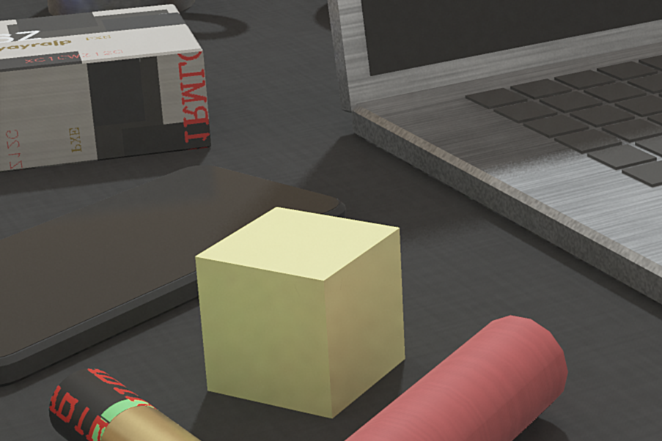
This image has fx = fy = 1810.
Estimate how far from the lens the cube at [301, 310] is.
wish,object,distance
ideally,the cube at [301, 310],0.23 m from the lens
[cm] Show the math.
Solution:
True size ≈ 5.2 cm
Edge pixels: (201, 317), (403, 308)
Size in the image = √((403 - 201)² + (317 - 308)²) = 202 px
Depth = focal length × true size / size in the image = 1810 × 5.2 / 202 = 46.6 cm
